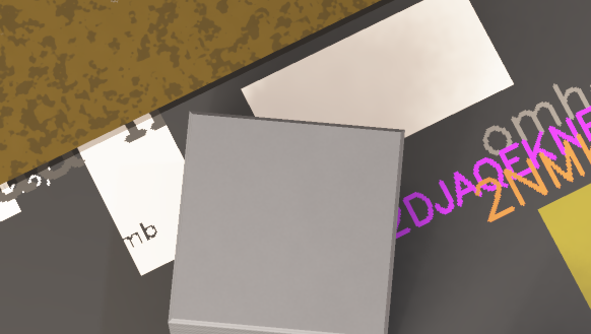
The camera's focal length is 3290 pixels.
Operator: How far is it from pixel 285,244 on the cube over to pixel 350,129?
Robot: 3.1cm
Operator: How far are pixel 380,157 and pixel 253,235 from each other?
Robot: 3.4cm
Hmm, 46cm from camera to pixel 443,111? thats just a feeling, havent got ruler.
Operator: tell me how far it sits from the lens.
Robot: 80.8cm
